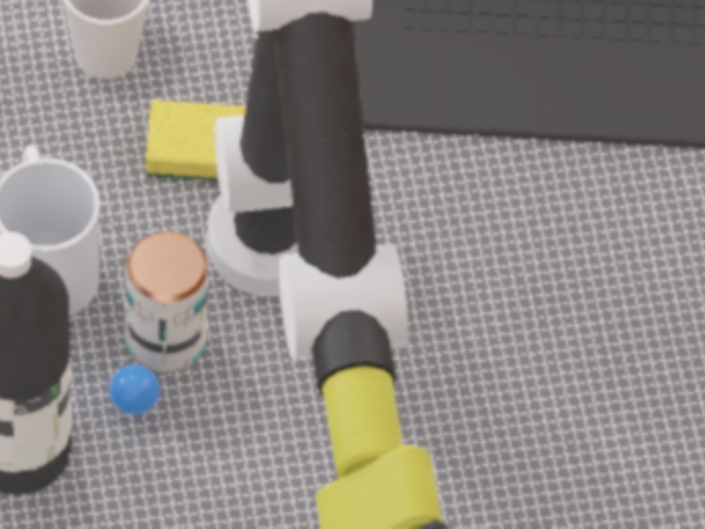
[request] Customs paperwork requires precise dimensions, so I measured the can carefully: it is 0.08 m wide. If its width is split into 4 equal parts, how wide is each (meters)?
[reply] It works out to 0.02 m.
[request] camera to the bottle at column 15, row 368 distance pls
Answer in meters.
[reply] Depth: 4.63 m.
